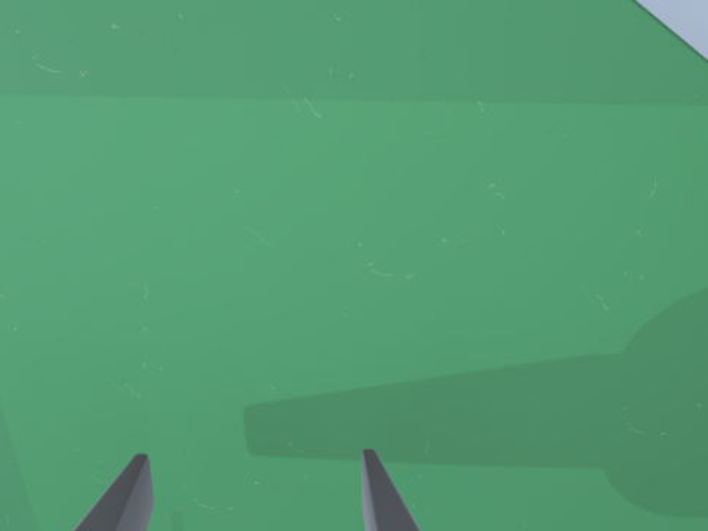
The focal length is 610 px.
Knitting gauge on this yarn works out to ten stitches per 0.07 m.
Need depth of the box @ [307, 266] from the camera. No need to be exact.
0.12 m
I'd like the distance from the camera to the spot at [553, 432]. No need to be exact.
0.14 m
